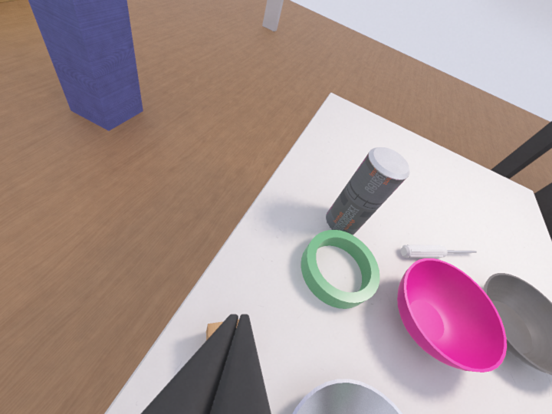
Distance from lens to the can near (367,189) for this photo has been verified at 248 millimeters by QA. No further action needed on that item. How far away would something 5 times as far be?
1240 millimeters

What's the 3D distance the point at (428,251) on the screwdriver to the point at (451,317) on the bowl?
about 71 millimeters

